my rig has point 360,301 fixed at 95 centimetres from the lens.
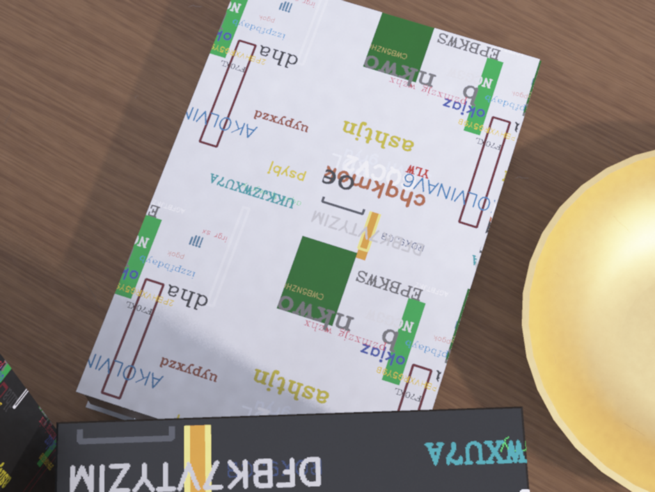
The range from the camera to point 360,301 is 95 centimetres.
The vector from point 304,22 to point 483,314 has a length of 23 centimetres.
